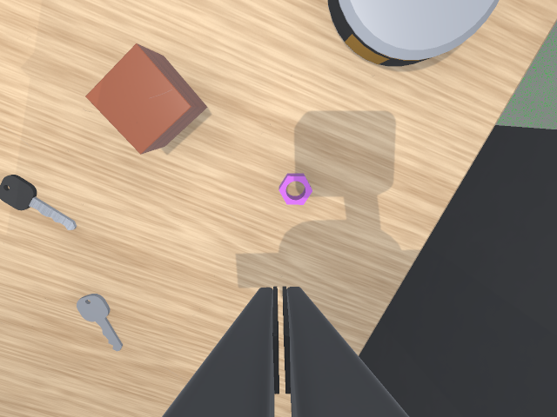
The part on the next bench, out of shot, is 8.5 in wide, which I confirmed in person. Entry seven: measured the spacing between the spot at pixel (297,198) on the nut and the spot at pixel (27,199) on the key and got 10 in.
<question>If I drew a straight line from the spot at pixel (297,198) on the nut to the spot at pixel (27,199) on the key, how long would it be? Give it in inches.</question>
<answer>10 in</answer>
